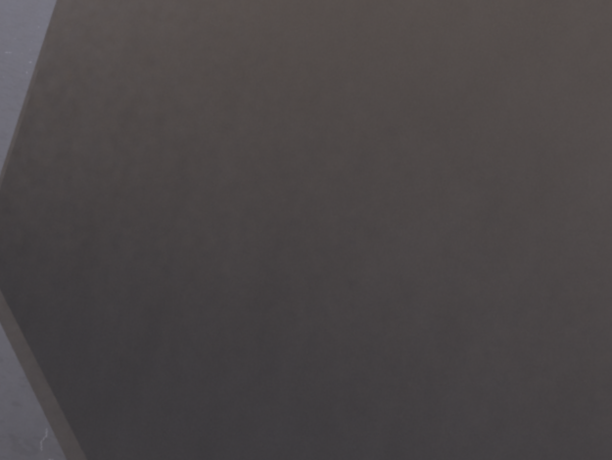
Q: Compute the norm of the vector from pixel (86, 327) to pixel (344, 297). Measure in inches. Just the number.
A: 8
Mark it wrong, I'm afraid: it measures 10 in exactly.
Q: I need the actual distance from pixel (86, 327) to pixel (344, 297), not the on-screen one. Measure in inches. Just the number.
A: 10
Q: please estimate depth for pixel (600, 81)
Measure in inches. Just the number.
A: 16.7
